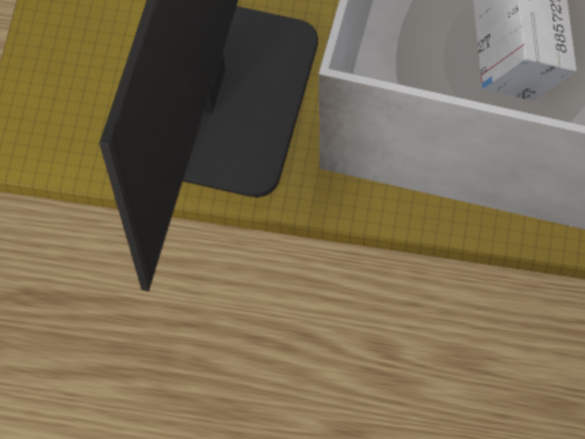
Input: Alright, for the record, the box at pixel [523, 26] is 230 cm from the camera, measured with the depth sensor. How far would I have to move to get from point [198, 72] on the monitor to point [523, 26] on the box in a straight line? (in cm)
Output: 44 cm
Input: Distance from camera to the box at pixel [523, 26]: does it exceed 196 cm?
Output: yes
